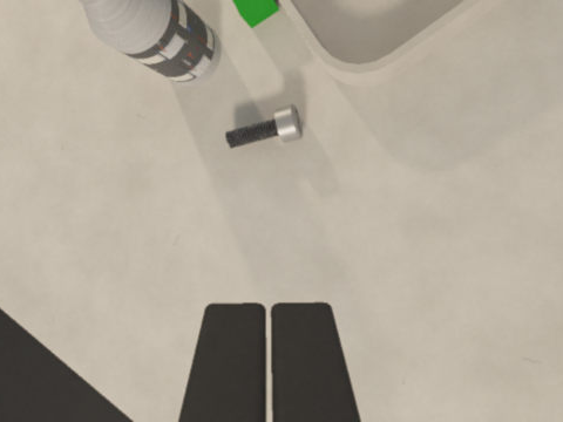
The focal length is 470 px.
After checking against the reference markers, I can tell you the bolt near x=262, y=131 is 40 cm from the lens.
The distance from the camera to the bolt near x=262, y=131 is 40 cm.
